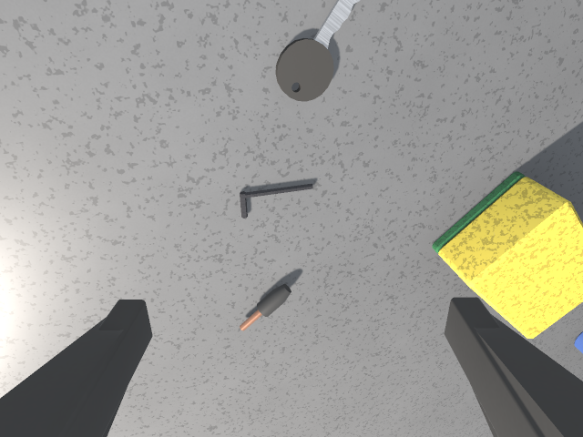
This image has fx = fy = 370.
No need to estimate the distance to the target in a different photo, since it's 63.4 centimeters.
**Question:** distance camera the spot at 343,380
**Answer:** 29.4 centimeters

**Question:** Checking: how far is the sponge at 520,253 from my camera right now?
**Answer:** 20 centimeters

